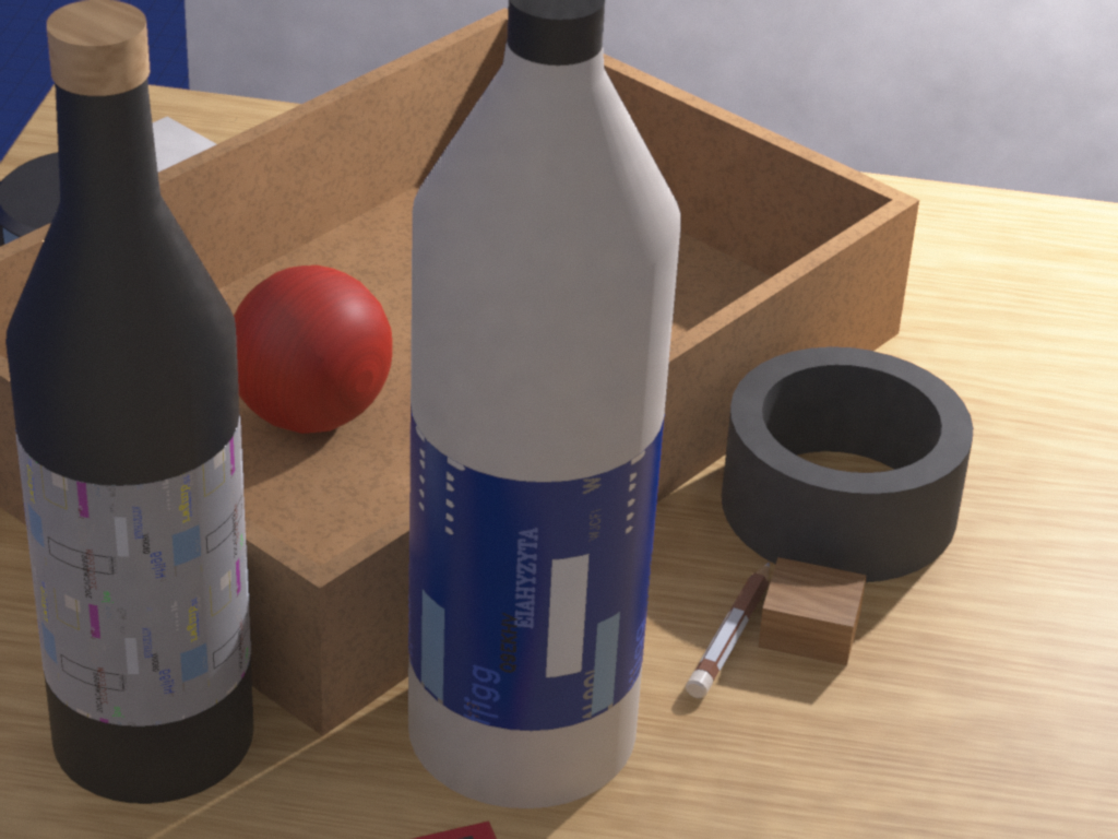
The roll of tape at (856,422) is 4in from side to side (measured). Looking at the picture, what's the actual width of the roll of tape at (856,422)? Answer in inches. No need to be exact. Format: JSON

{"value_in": 4}

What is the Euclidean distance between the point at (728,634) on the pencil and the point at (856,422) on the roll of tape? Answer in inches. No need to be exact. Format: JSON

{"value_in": 6}

